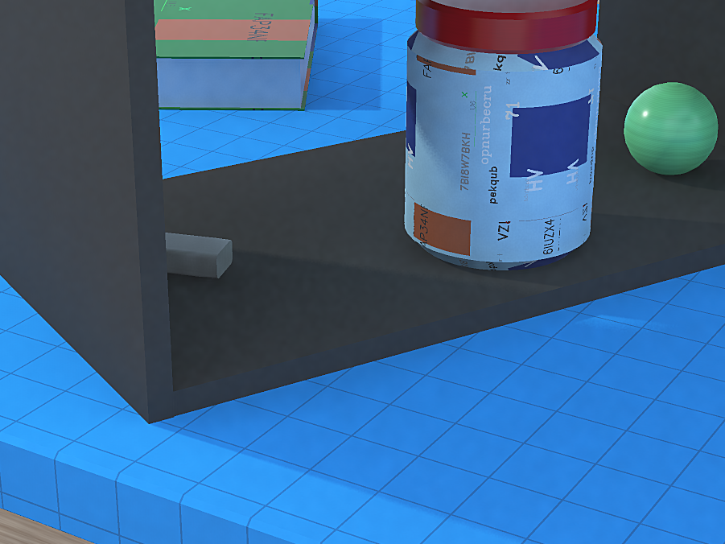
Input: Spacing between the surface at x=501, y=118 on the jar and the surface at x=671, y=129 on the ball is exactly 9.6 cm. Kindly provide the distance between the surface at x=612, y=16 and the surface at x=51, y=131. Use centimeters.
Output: ~25.7 cm
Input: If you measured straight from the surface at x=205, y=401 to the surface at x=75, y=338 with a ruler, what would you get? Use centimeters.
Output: ~4.8 cm
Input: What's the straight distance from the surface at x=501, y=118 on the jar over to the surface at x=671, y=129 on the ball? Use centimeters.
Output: 9.6 cm
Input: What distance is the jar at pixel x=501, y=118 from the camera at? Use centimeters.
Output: ~43.7 cm
